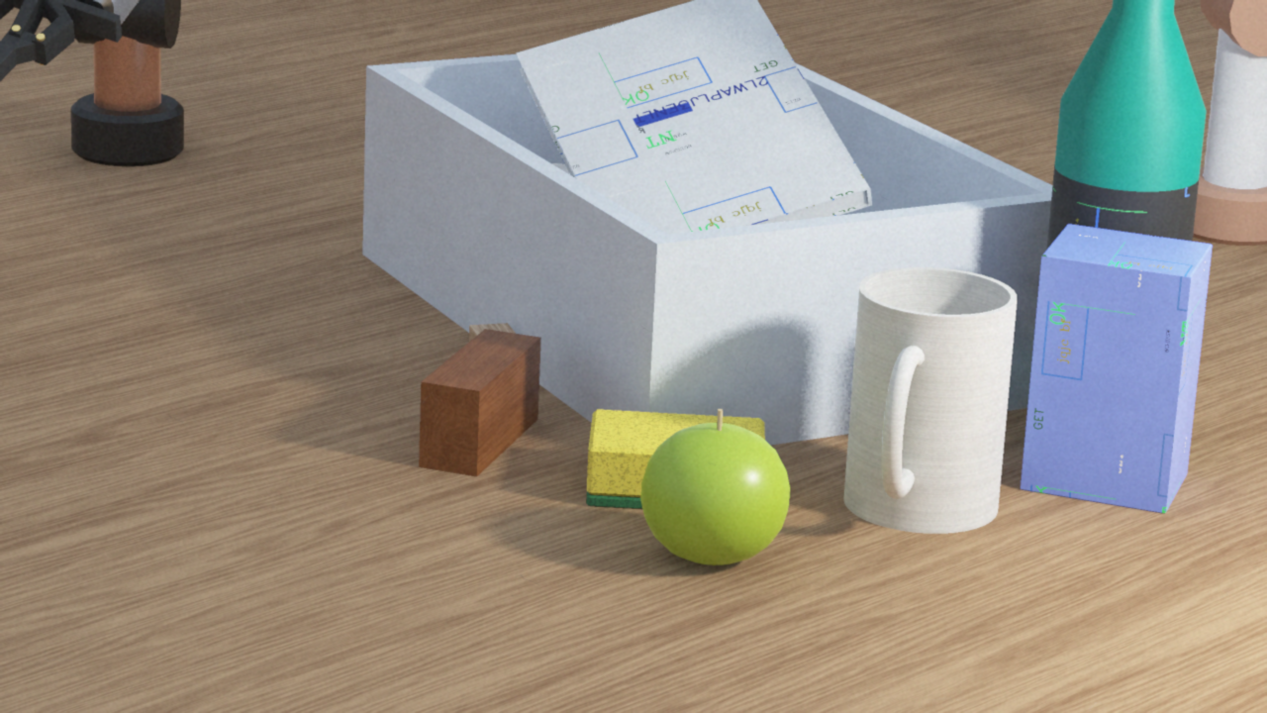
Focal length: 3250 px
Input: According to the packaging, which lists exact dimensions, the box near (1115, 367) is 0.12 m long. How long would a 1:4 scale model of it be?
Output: Going by the figure you gave, it's 0.03 m.
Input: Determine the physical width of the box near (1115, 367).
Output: 0.07 m
